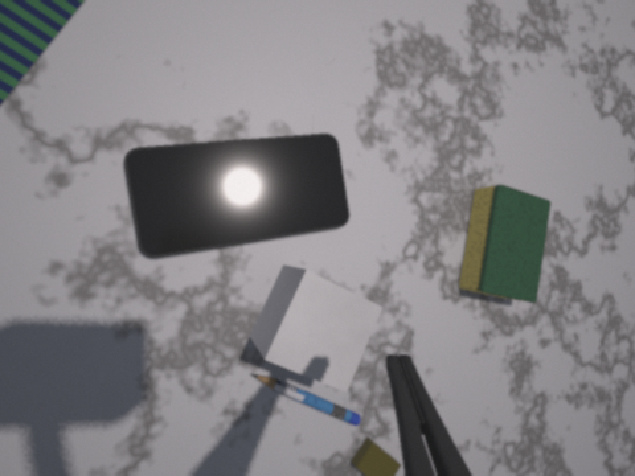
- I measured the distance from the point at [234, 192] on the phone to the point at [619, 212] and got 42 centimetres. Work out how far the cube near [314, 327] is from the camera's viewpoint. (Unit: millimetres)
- 229 millimetres.
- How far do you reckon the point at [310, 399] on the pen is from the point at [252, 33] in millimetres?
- 284 millimetres.
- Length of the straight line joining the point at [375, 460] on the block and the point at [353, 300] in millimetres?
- 151 millimetres.
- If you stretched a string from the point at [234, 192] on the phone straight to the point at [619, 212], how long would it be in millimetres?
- 420 millimetres.
